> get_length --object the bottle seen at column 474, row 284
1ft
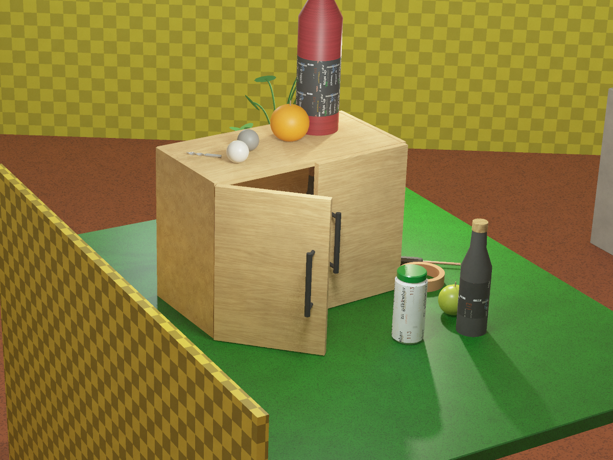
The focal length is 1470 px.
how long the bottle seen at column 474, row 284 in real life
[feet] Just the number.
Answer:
1
